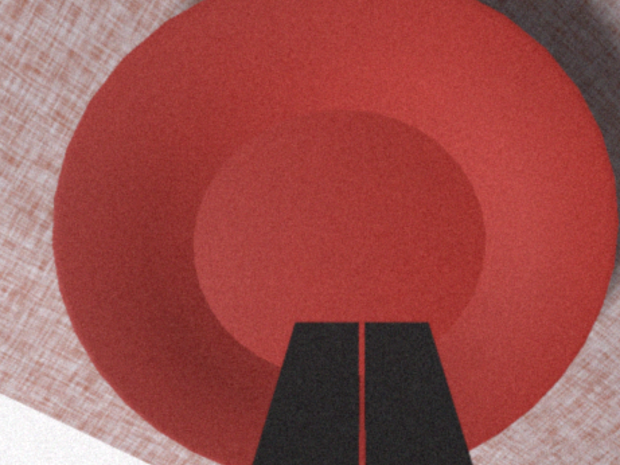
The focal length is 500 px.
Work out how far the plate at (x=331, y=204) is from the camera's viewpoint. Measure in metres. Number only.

0.209

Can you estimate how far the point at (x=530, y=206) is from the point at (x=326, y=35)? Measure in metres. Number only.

0.106

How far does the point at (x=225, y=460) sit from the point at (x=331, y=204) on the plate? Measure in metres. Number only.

0.128

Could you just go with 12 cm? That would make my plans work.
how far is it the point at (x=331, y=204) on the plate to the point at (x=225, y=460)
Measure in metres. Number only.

0.128

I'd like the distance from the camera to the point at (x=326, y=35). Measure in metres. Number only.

0.174

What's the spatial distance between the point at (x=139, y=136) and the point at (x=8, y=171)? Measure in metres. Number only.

0.063

